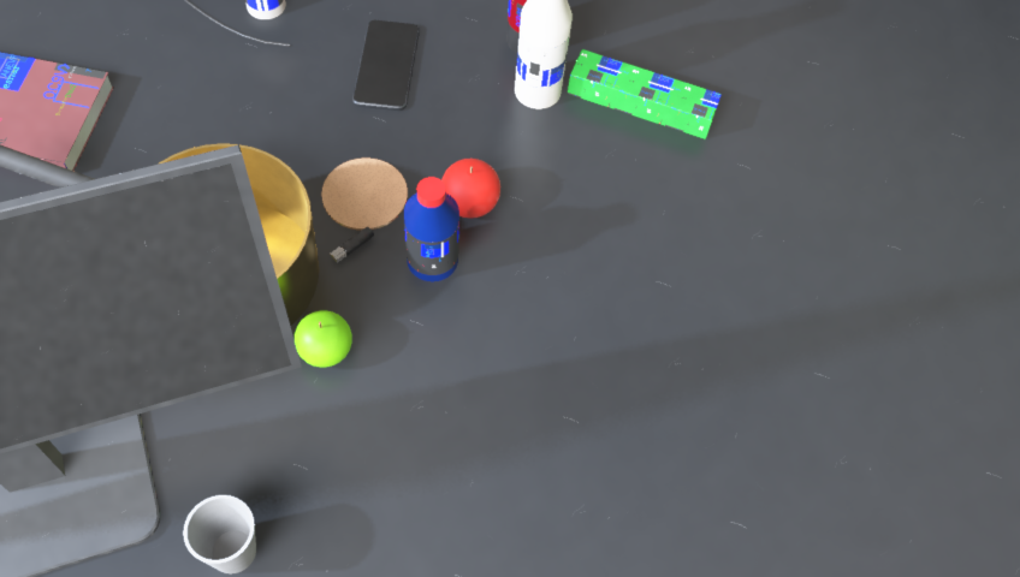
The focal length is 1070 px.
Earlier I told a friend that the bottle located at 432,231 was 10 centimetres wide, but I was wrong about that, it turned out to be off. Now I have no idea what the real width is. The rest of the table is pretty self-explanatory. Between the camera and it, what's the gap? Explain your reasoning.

Actual size ≈ 5.7 cm
Edge pixels: (405, 228), (458, 228)
Size in the image = 458 - 405 = 53 px
Depth = focal length × actual size / size in the image = 1070 × 5.7 / 53 = 115.1 cm
